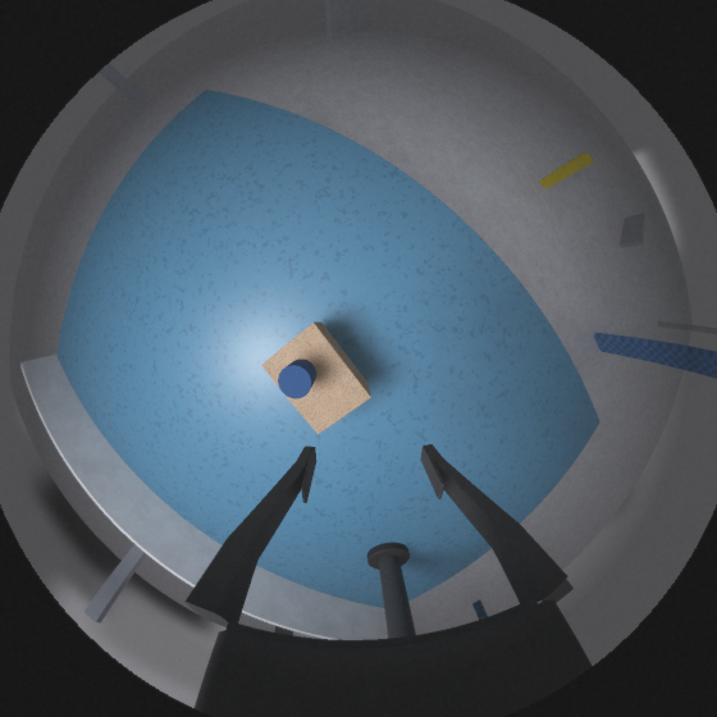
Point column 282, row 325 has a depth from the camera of 12.4 inches.
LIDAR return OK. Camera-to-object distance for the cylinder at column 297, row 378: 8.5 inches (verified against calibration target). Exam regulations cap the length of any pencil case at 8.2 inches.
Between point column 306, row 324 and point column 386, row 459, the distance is 9.2 inches.
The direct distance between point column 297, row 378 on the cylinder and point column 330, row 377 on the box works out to 1.8 inches.
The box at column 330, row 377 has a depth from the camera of 10 inches.
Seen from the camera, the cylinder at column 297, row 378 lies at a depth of 8.5 inches.
